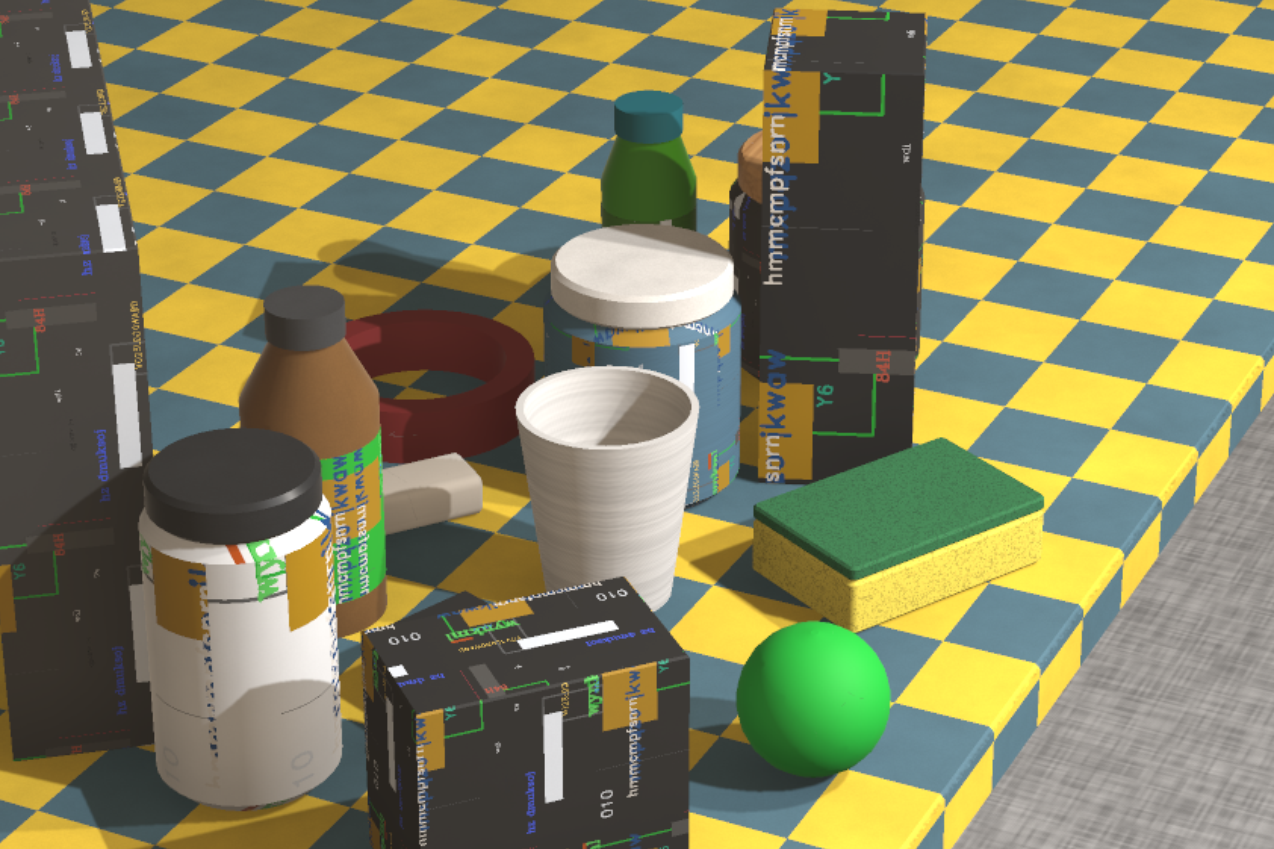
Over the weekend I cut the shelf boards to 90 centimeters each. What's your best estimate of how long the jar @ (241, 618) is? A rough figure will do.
13 centimeters.
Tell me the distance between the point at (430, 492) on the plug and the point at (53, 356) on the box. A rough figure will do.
25 centimeters.
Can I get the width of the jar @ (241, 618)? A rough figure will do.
6 centimeters.
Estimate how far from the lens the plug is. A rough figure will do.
135 centimeters.
